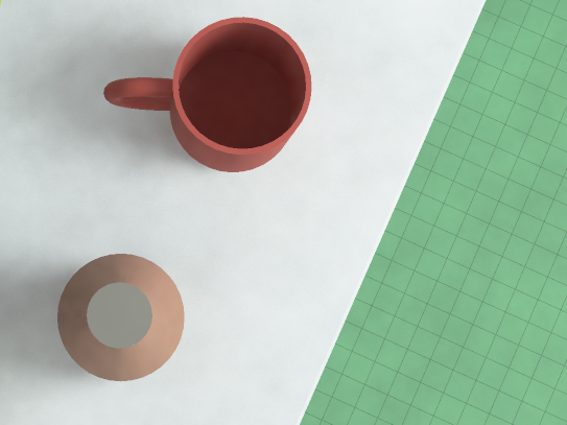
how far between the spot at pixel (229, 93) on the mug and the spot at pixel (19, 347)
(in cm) Roughly 18.6 centimeters
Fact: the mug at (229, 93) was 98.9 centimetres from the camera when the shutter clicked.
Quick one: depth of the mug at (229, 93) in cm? 98.9 centimeters
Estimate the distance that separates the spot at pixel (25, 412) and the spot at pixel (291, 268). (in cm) Roughly 17 centimeters
